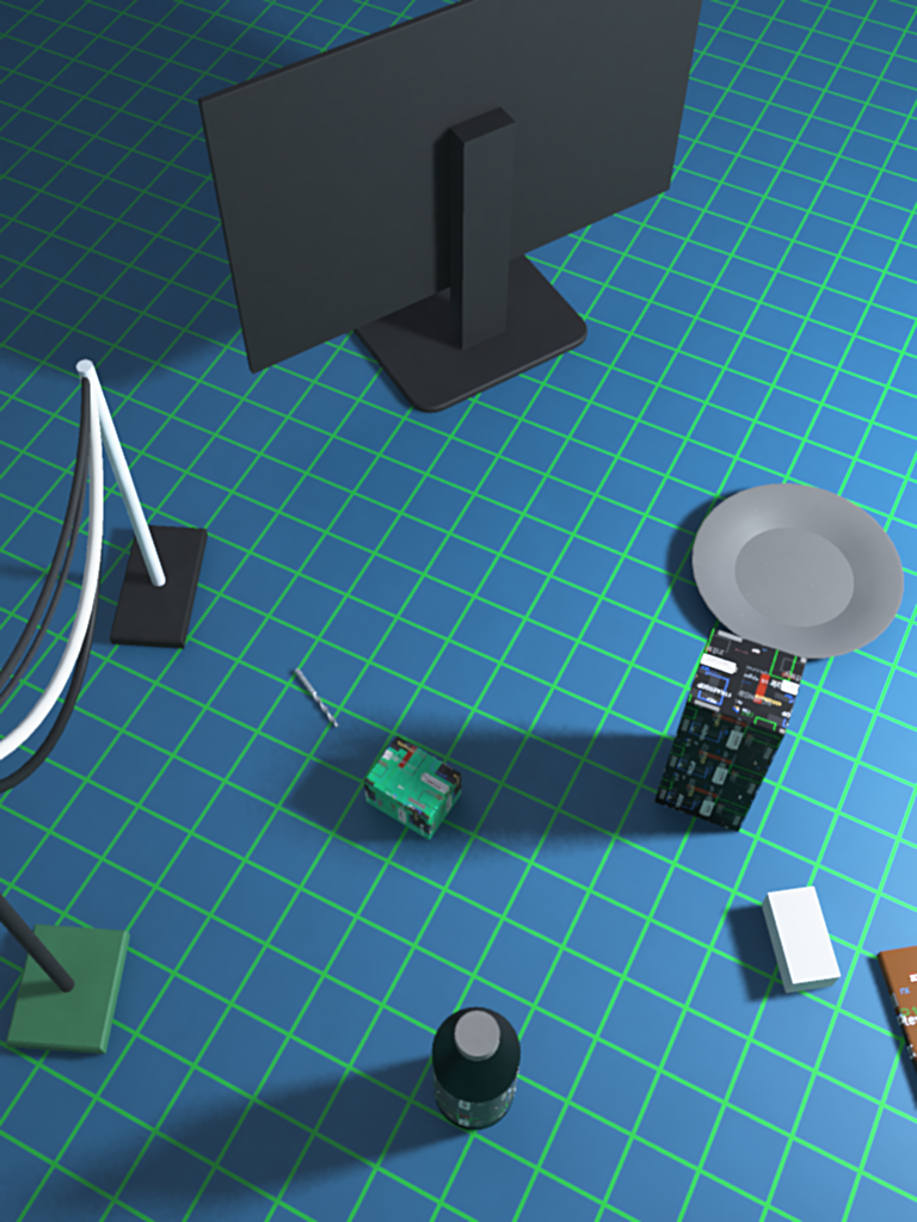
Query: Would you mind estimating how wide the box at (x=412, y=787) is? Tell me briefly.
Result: My estimate is 73 millimetres.
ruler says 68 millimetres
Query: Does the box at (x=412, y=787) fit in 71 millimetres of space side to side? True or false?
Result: True.
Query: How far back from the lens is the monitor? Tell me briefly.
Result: 1169 millimetres from the camera.
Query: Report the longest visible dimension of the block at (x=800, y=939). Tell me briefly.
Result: It's 73 millimetres long.
